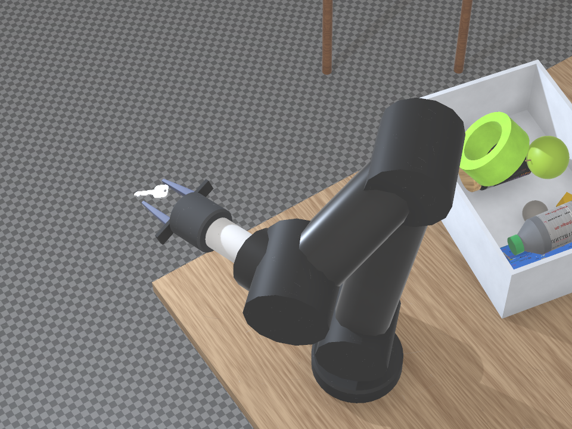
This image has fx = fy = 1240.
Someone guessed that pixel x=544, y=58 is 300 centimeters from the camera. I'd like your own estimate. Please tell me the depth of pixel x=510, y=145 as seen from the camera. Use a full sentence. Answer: Pixel x=510, y=145 has a depth from the camera of 195 centimeters.
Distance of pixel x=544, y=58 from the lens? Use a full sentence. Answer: Pixel x=544, y=58 sits 360 centimeters from the camera.
